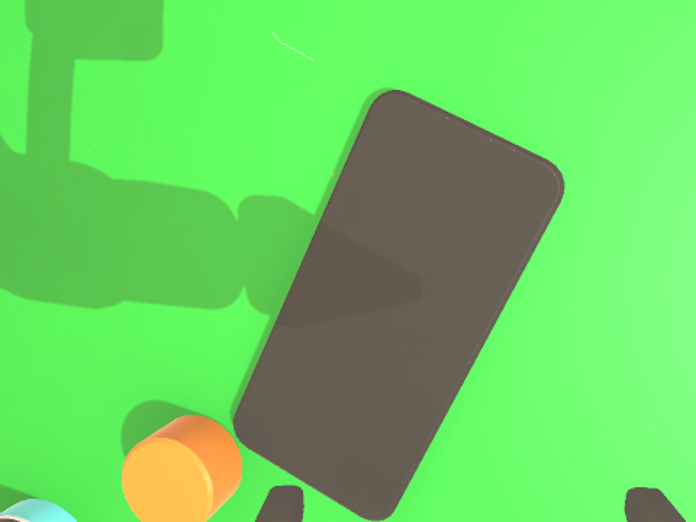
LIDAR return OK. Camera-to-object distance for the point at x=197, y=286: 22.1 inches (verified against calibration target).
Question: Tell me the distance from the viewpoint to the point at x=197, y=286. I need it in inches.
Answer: 22.1 inches.

